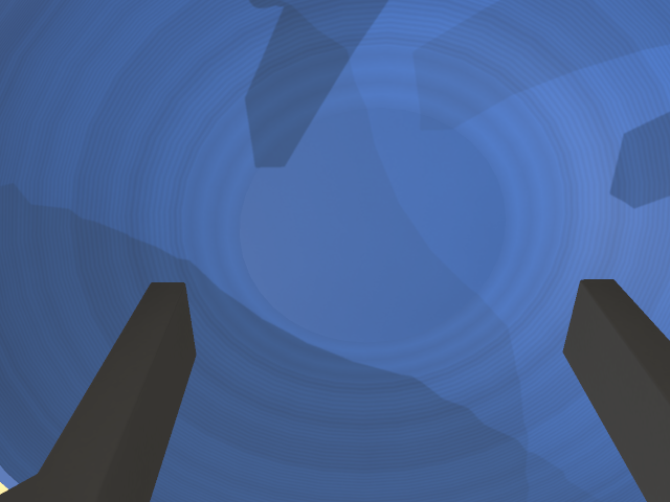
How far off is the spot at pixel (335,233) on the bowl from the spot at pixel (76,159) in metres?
0.061

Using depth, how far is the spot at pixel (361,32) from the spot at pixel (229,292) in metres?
0.073

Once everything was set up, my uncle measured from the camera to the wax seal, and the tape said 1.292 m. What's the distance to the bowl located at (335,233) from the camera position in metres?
0.143

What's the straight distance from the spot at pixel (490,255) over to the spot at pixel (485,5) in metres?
0.063

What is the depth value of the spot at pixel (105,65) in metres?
0.102

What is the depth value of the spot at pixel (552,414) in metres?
0.154

